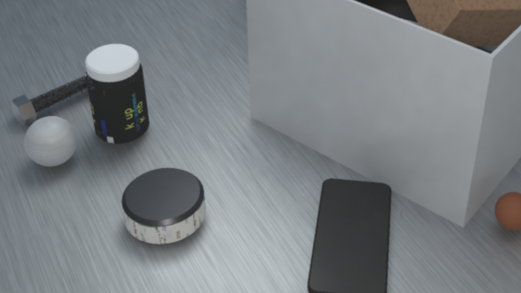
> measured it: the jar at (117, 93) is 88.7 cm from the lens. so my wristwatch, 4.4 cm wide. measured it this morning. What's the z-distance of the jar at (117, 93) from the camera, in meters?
0.887 metres
